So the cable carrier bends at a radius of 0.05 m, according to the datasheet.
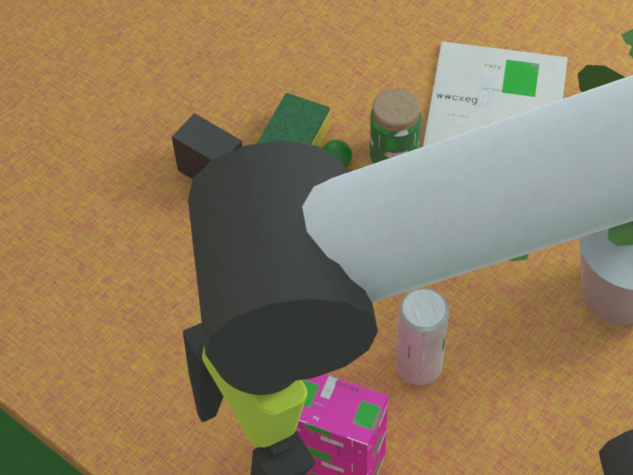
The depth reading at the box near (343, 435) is 1.33 m.
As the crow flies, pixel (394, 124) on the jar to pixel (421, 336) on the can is 0.29 m.
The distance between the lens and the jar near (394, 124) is 1.6 m.
